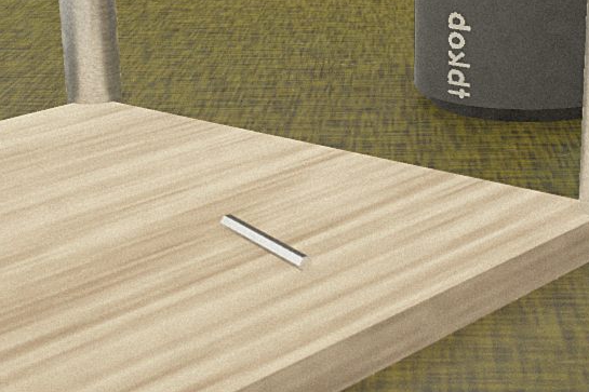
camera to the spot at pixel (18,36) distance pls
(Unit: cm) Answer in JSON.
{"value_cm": 67.2}
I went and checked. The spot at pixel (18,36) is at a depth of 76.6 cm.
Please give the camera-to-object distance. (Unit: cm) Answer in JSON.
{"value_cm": 76.6}
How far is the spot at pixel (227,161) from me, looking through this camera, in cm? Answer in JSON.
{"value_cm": 47.5}
